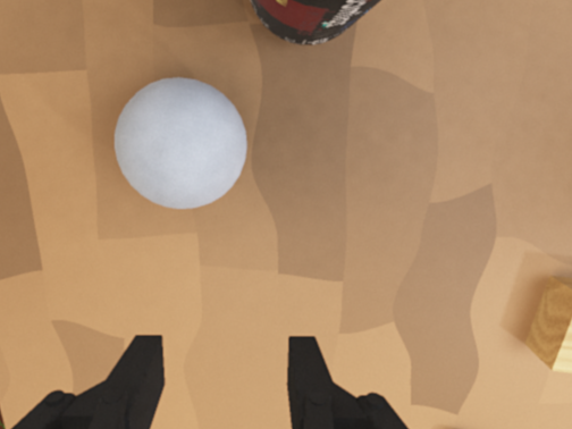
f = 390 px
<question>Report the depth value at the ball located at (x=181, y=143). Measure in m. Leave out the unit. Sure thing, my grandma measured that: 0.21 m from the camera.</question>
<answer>0.21</answer>
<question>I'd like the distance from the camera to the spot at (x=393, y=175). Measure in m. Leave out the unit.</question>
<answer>0.31</answer>
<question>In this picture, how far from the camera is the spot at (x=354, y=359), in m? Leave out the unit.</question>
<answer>0.35</answer>
